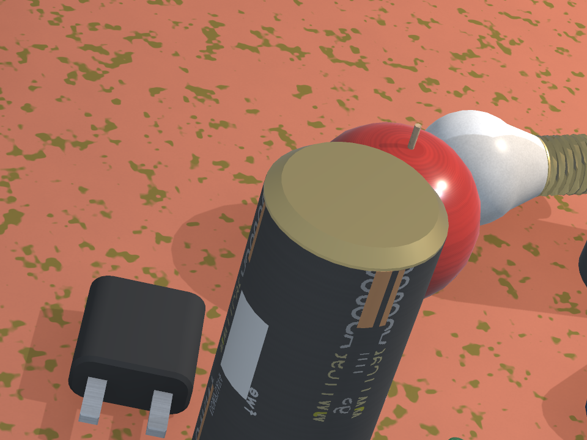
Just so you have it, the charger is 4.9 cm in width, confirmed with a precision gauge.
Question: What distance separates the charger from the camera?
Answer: 67.8 cm

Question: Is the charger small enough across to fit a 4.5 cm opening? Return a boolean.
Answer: false

